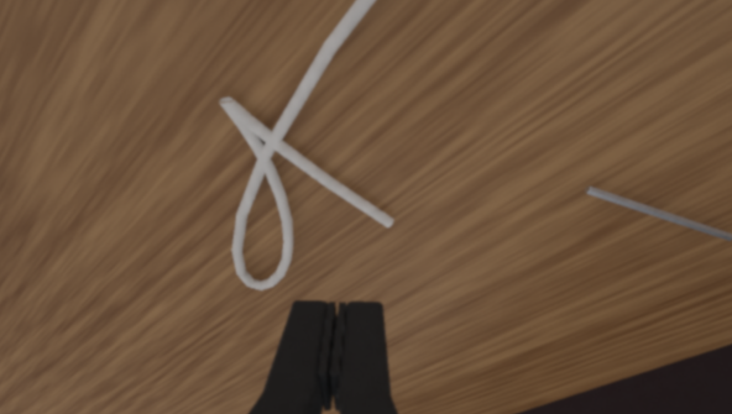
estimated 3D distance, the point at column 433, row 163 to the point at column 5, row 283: 9 inches.
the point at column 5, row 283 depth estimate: 9 inches.
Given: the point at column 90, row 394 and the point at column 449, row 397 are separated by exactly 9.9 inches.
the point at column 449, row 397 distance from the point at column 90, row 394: 9.9 inches.
